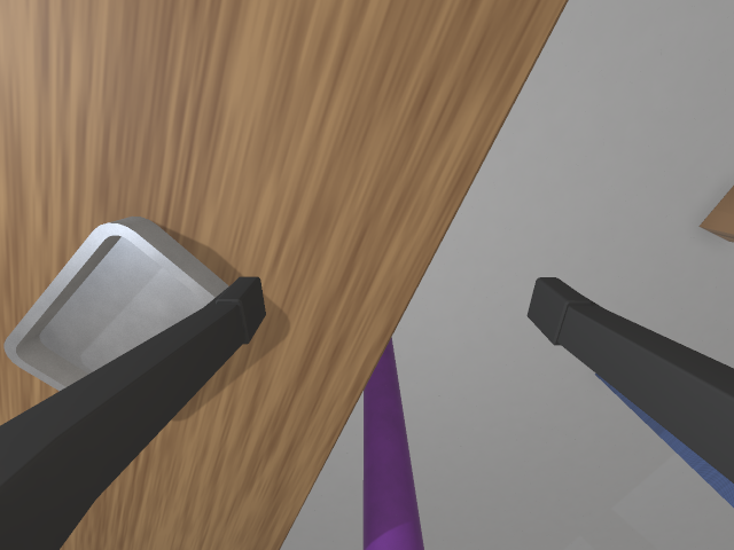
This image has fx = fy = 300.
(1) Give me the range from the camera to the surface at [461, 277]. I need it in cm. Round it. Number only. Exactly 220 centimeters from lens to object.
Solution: 220
